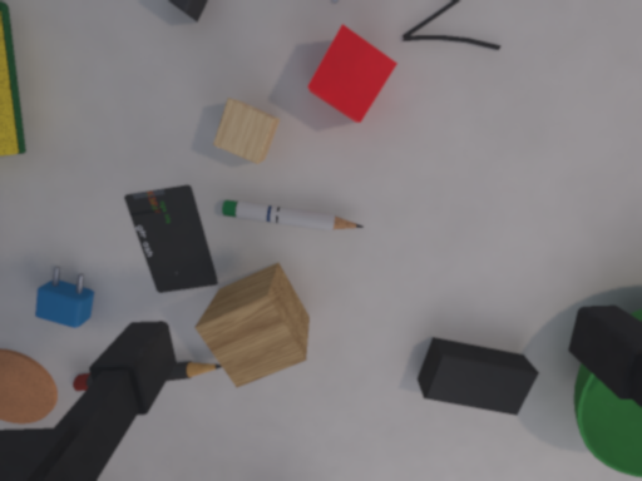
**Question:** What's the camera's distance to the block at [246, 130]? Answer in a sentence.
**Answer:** Along the camera's viewing axis, the block at [246, 130] is 21.9 centimeters out.

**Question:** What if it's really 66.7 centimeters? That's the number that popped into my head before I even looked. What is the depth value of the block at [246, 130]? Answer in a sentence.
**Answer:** The range from the camera to the block at [246, 130] is 21.9 centimeters.

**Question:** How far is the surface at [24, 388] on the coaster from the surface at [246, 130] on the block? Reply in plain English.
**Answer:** Straight-line distance, the surface at [24, 388] on the coaster to the surface at [246, 130] on the block: 33 centimeters.

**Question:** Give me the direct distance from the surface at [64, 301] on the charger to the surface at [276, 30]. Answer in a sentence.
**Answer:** Taking depth into account, the surface at [64, 301] on the charger and the surface at [276, 30] are 26 centimeters apart.

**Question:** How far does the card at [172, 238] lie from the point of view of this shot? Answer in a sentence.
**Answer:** The card at [172, 238] has a depth from the camera of 27.5 centimeters.

